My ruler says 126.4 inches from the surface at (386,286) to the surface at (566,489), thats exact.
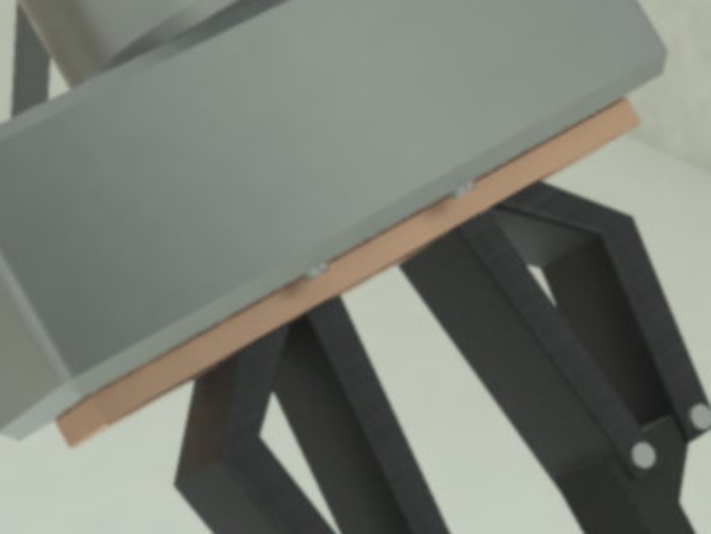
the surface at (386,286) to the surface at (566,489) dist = 126.4 inches
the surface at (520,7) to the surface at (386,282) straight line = 127.3 inches
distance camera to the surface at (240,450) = 15.1 inches
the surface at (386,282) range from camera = 143.8 inches
